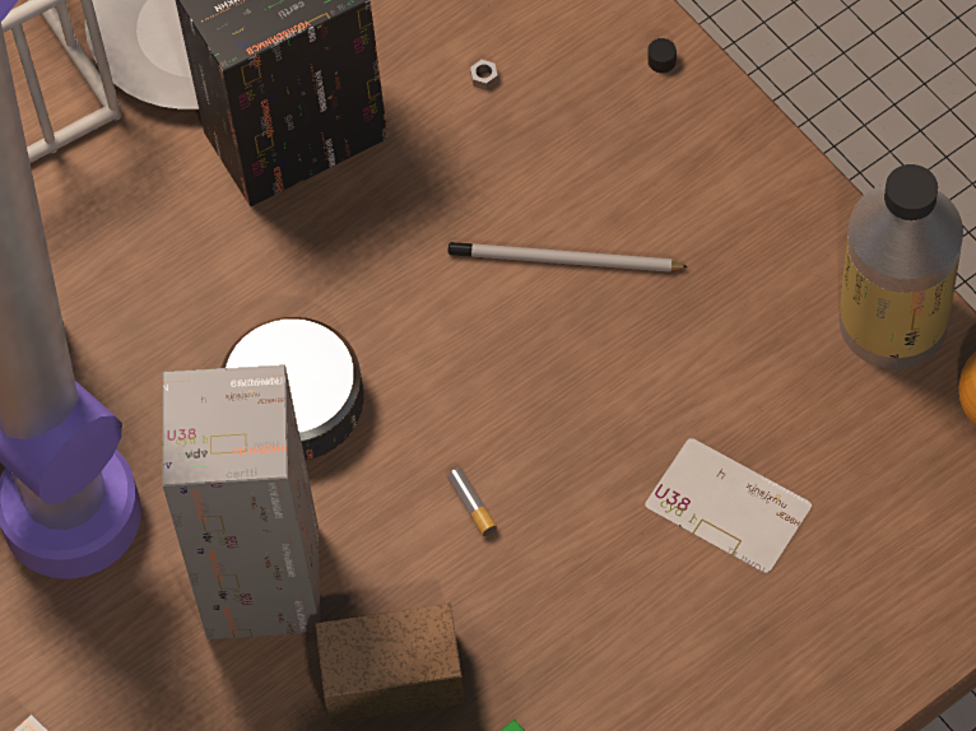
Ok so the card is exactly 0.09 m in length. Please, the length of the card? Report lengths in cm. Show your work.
Physical span = 9.0 cm, as given
So the length is 9.0 cm.
